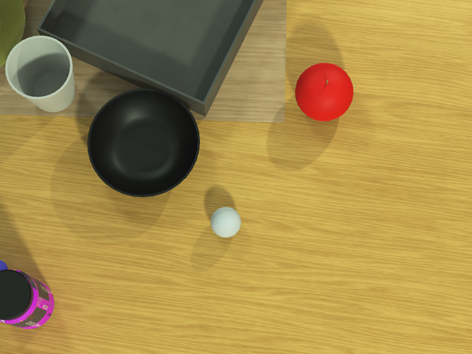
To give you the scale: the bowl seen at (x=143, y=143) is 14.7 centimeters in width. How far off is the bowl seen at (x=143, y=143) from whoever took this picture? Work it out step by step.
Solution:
Physical span = 14.7 cm (your figure)
Edges: (87, 142), (199, 142)
Span in pixels = 199 - 87 = 112 px
Focal length ≈ 920 px
Depth = focal length * physical span / span in pixels = 920 * 14.7 / 112 = 120.8 cm
